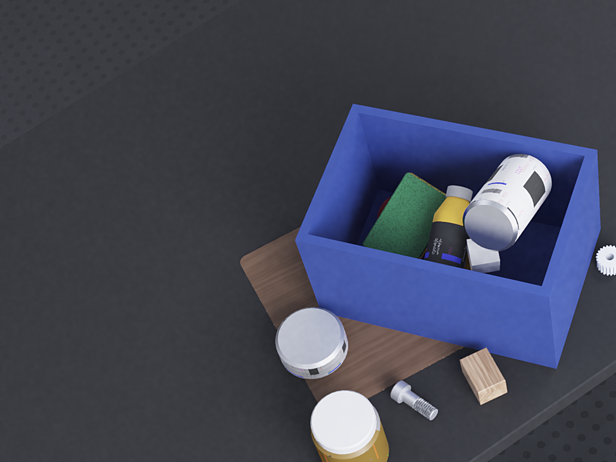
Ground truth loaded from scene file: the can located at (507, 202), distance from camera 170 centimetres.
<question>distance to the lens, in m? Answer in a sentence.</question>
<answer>The depth of the can located at (507, 202) is 1.7 m.</answer>
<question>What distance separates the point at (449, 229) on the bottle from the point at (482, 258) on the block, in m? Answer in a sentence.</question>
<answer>As the crow flies, the point at (449, 229) on the bottle to the point at (482, 258) on the block is 0.06 m.</answer>
